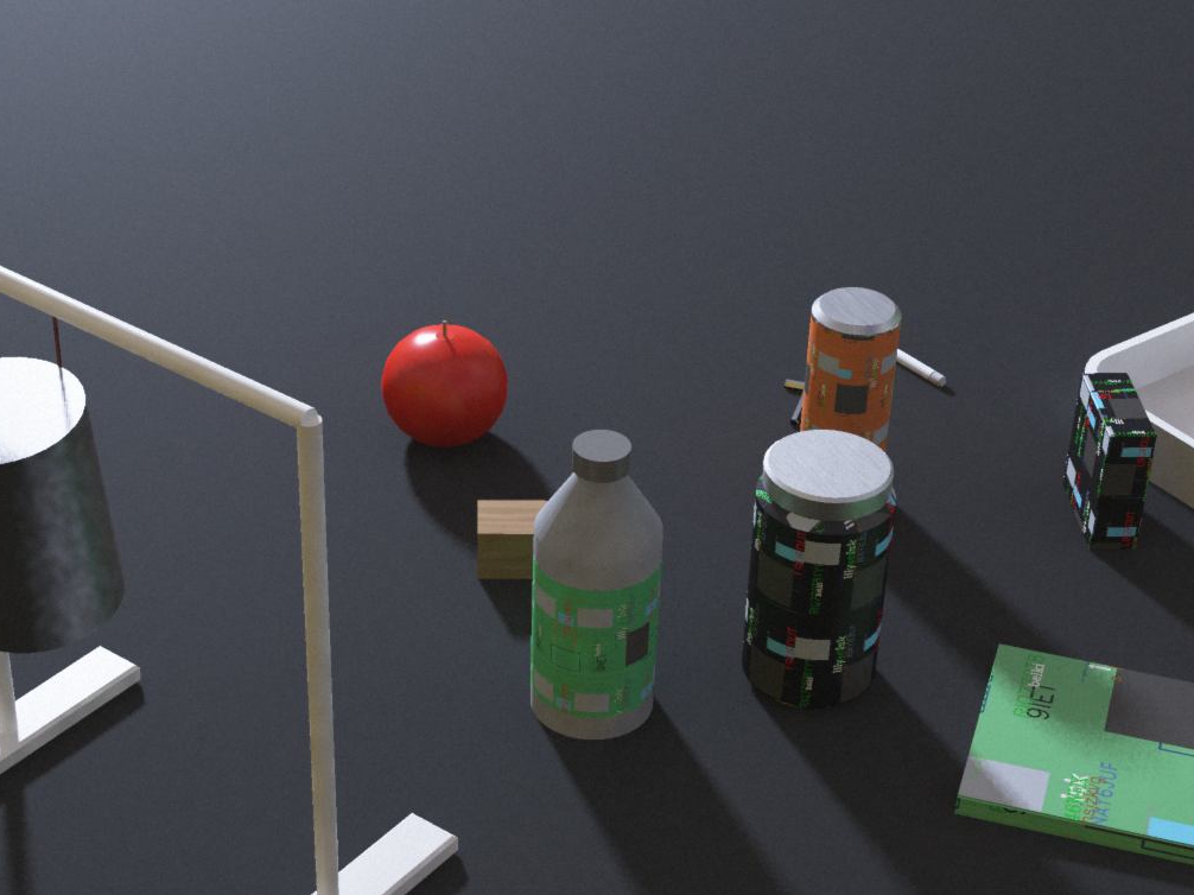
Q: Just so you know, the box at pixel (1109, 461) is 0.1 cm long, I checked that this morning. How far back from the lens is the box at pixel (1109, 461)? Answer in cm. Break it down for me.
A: 0.1 cm can't be right, so I'll go by the picture.
Real span ≈ 10.8 cm
Edge pixels: (1095, 548), (1124, 373)
Span in the image = √((1124 − 1095)² + (548 − 373)²) = 177 px
Focal length ≈ 2490 px
Depth = focal length × real span ÷ span in the image = 2490 × 10.8 ÷ 177 = 151.9 cm
